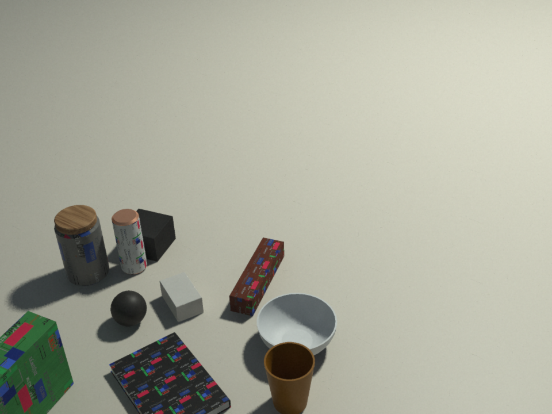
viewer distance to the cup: 1.22 metres
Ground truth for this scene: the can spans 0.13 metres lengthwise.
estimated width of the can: 0.05 metres
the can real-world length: 0.13 metres
